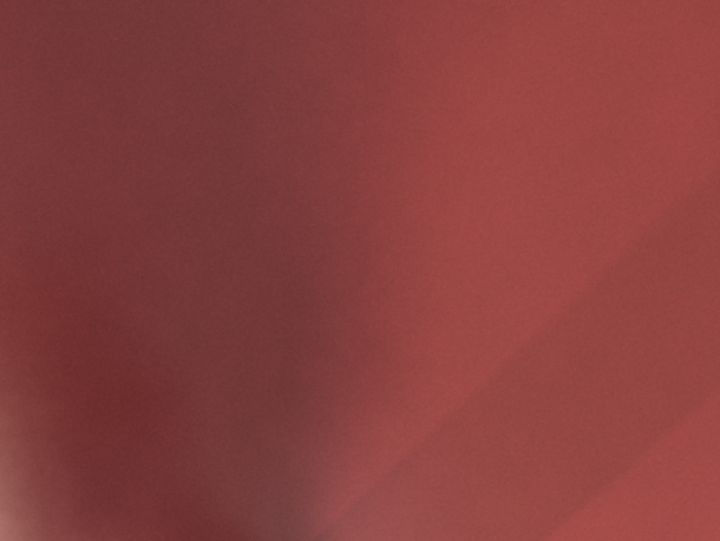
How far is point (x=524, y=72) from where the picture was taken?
4.5 in

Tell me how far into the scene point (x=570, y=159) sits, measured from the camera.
4.7 in

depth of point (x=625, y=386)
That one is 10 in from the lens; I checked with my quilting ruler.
10 in

